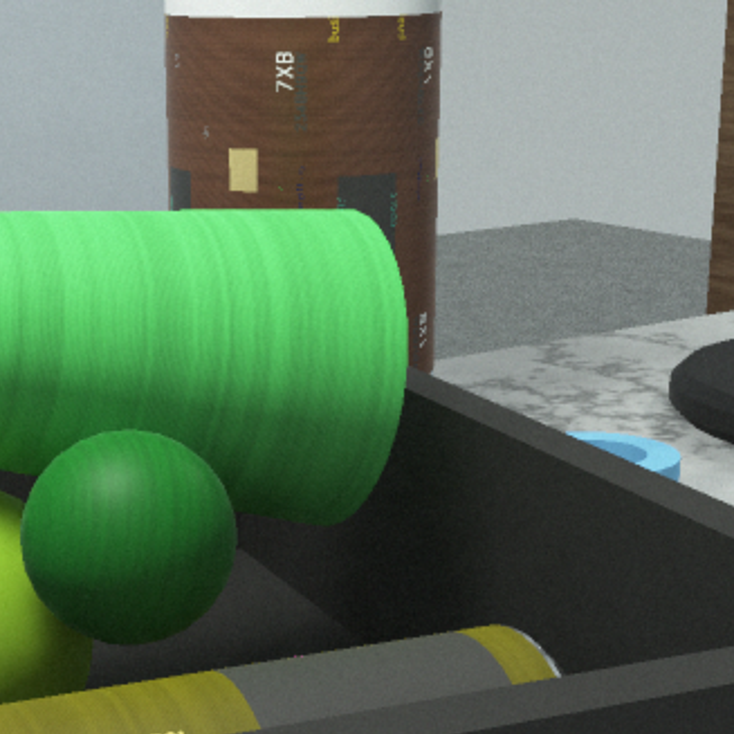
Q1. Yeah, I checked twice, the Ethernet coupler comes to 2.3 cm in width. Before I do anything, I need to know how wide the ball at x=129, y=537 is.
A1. 4.1 cm

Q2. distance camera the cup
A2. 36.9 cm

